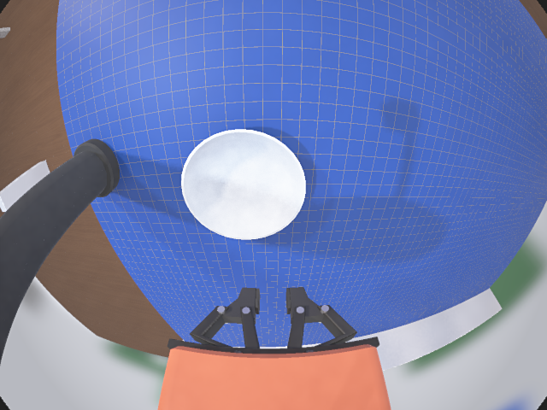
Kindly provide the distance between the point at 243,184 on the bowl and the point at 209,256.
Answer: Roughly 15.5 cm in a straight line.
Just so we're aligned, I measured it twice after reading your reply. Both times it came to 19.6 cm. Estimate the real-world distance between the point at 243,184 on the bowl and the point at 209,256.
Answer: 19.6 cm
